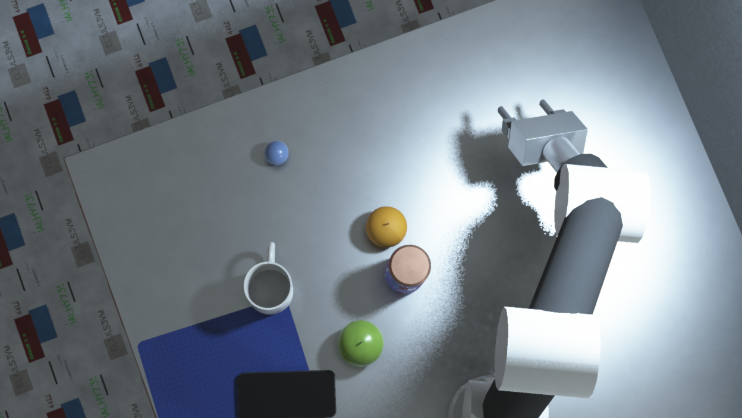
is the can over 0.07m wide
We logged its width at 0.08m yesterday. yes
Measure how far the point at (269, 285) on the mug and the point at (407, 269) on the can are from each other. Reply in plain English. 0.31m
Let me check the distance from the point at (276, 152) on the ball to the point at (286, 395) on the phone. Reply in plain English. It comes to 0.48m.
